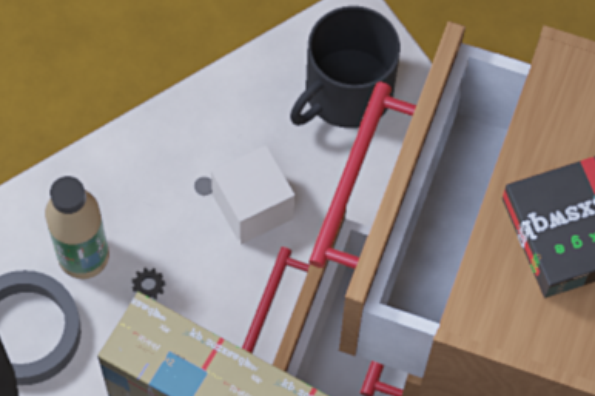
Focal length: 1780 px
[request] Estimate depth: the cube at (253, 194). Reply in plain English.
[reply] Its depth is about 1.594 m.
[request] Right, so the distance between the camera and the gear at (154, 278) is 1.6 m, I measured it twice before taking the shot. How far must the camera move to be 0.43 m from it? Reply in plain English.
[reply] That comes to 1.17 m.
